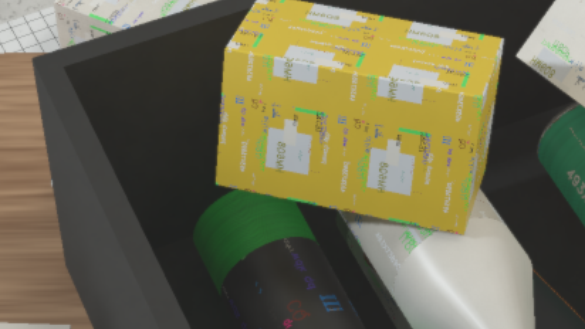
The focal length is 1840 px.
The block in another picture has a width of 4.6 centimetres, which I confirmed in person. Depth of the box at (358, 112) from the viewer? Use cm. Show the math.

True span ≈ 13.0 cm
Opposite edges: (222, 88), (488, 137)
Span in pixels = √((488 − 222)² + (137 − 88)²) = 270 px
Distance = focal length × true span ÷ span in pixels = 1840 × 13.0 ÷ 270 = 88.6 cm
